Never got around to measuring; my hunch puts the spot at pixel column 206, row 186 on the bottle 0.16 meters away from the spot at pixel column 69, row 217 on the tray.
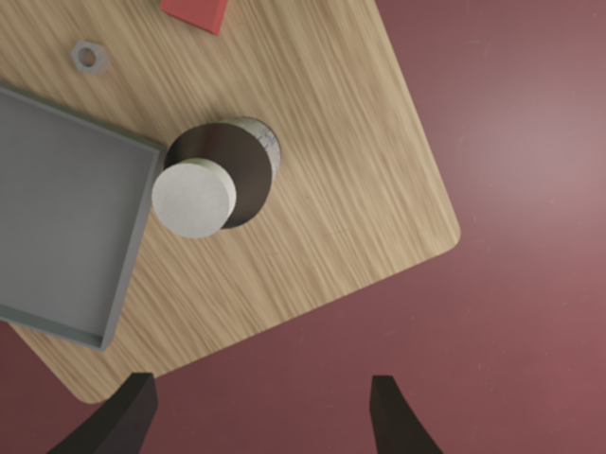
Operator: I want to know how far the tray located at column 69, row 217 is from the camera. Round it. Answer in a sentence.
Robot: The distance from the camera to the tray located at column 69, row 217 is 0.29 meters.
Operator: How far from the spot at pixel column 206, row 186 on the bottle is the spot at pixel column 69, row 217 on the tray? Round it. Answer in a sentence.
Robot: The direct distance between the spot at pixel column 69, row 217 on the tray and the spot at pixel column 206, row 186 on the bottle works out to 0.21 meters.
